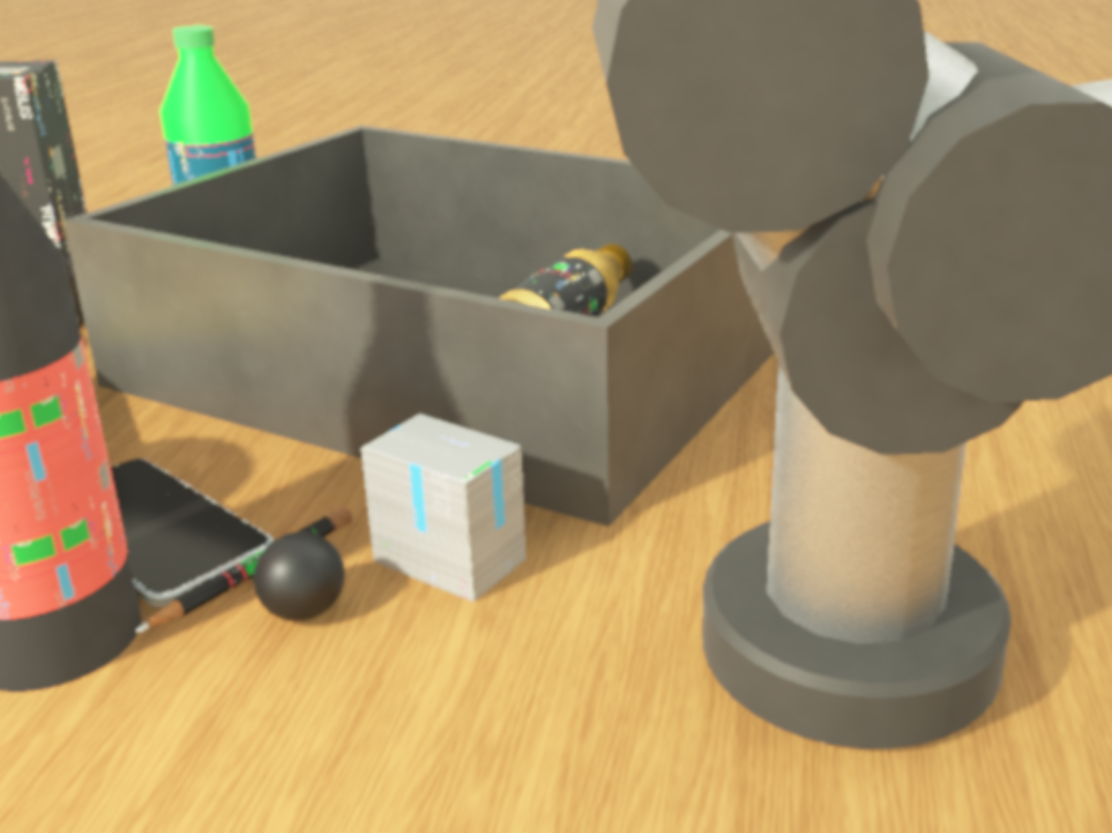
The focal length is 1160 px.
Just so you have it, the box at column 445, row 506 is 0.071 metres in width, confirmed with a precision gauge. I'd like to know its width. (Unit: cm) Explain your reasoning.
Actual span = 7.1 cm (from the question)
So the width is 7.1 cm.
